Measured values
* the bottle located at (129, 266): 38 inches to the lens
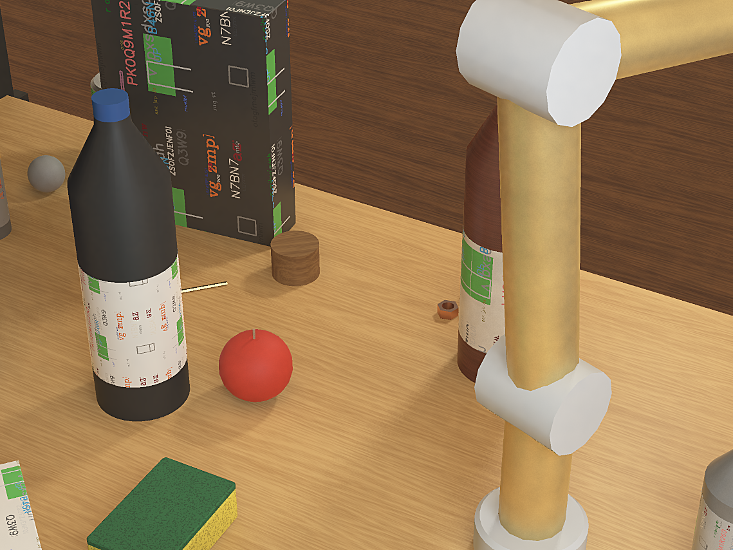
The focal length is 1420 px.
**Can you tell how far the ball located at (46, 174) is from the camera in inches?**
50.7 inches.

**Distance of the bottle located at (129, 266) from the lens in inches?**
38 inches.

